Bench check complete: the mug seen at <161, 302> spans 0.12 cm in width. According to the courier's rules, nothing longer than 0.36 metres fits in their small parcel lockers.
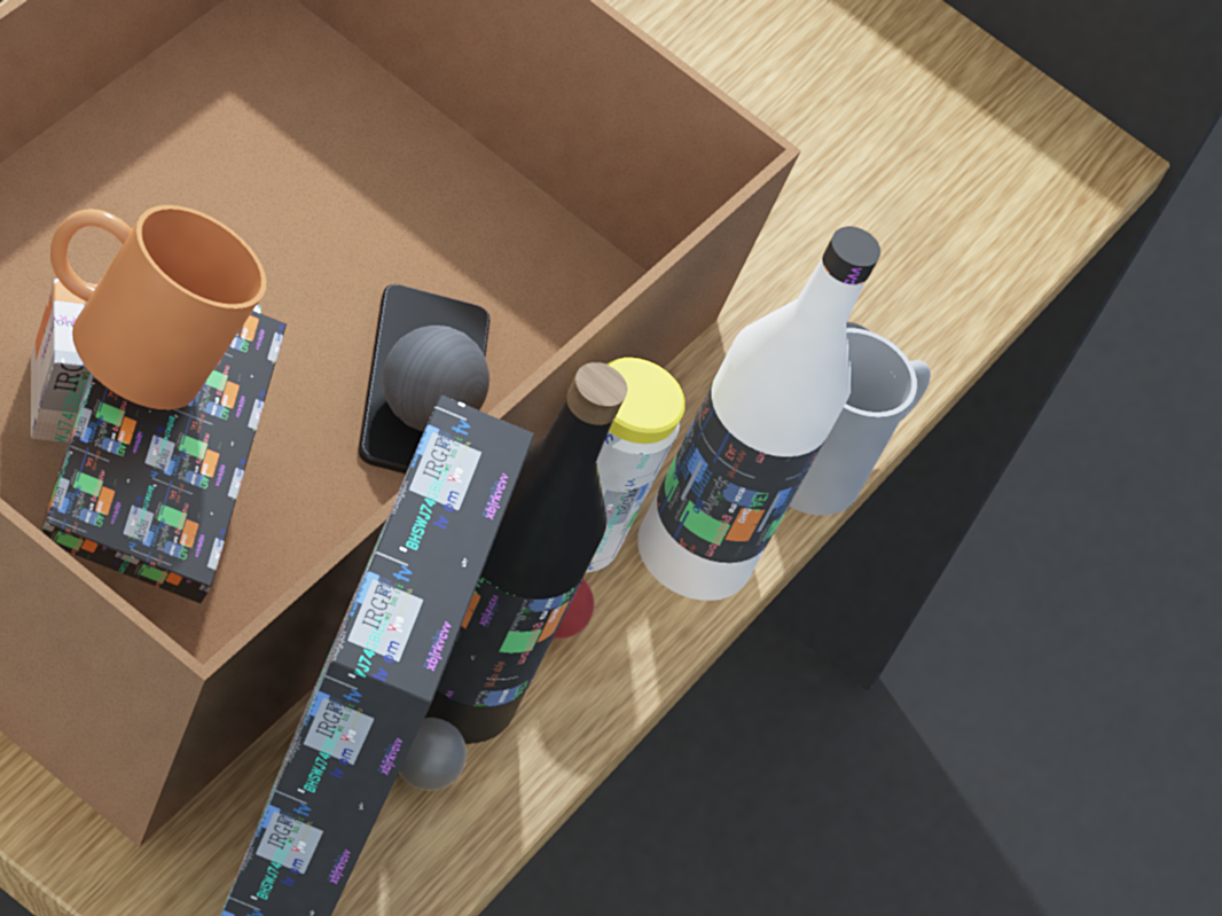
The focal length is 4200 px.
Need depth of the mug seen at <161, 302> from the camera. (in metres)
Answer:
2.38 metres, roughly.
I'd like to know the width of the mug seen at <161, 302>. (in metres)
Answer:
It looks closer to 0.12 metres, so I'd double-check that 0.12 cm.
